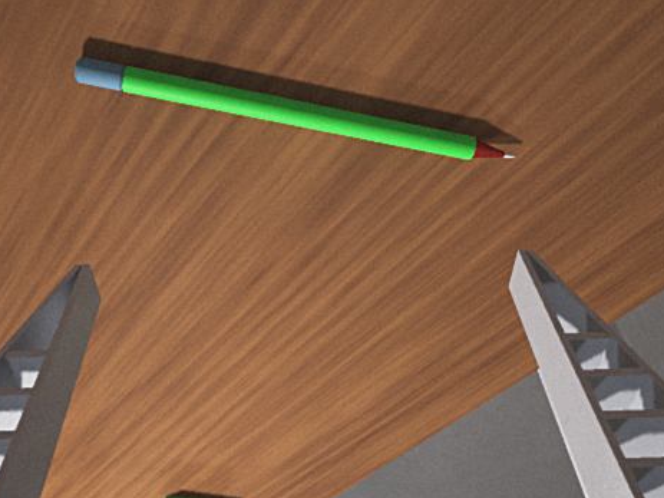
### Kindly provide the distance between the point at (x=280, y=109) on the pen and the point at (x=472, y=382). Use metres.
0.167

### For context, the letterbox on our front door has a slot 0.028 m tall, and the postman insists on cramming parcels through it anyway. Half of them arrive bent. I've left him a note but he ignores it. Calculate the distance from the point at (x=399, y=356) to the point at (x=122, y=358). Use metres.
0.12

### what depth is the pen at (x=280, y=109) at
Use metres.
0.18

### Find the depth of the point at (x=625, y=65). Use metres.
0.184

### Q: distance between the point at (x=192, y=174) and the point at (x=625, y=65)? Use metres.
0.138

